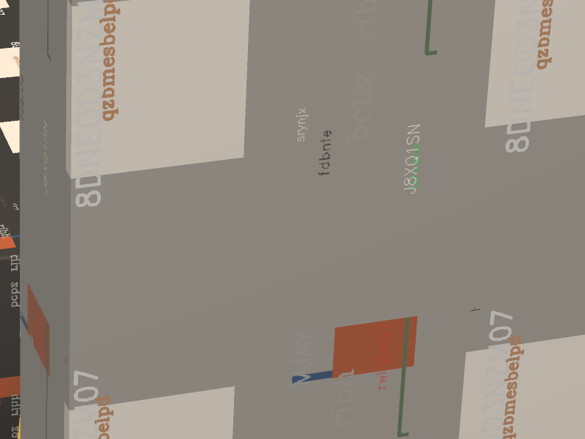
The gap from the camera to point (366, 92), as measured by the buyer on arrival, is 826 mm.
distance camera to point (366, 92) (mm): 826
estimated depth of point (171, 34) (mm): 797
